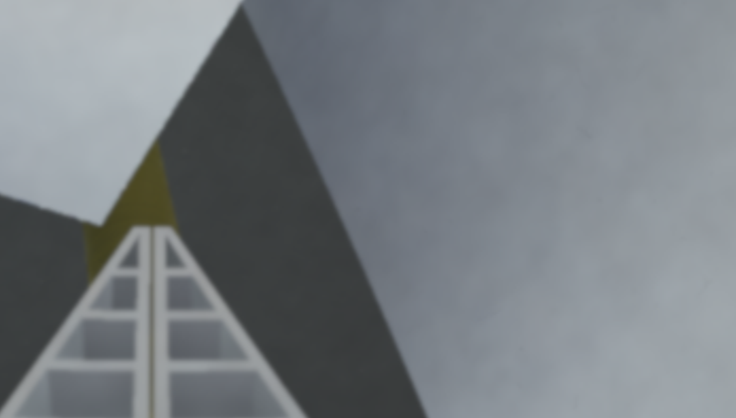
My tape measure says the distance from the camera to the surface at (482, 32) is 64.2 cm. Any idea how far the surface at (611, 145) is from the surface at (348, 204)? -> It comes to 26.2 cm.
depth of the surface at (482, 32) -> 64.2 cm from the camera.
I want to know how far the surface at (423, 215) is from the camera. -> That's 64.1 cm.
